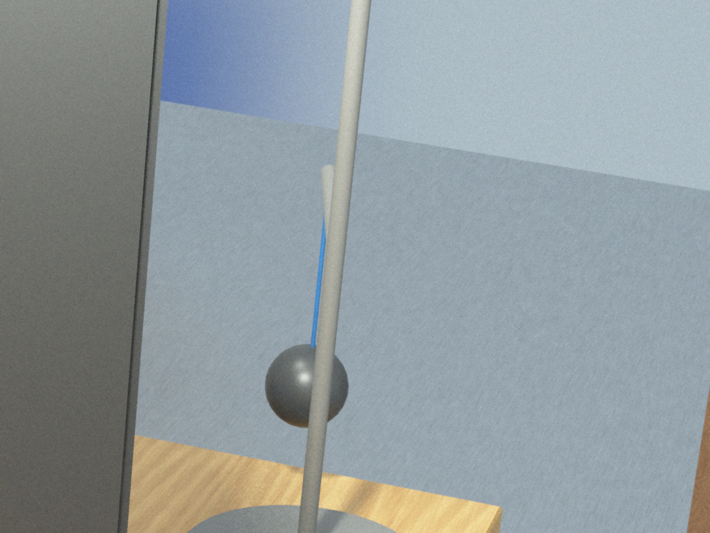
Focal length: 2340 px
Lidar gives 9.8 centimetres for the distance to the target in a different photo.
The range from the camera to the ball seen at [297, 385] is 147.1 centimetres.
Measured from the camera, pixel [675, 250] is 528 centimetres away.
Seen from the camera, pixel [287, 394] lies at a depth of 147.3 centimetres.
